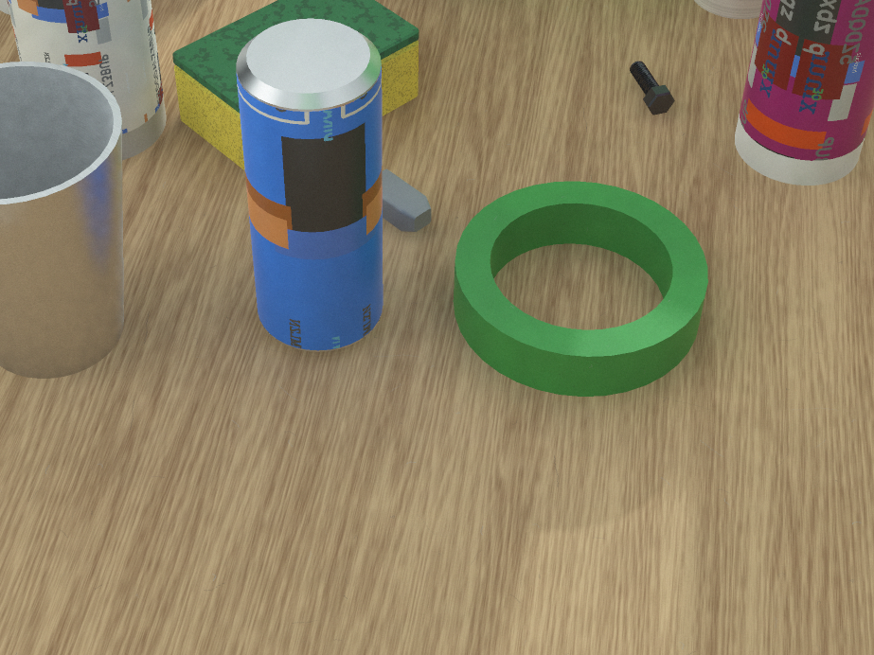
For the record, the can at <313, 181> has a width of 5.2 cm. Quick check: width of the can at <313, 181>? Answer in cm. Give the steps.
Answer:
Physical span ≈ 5.2 cm (as stated)
Answer: 5.2 cm
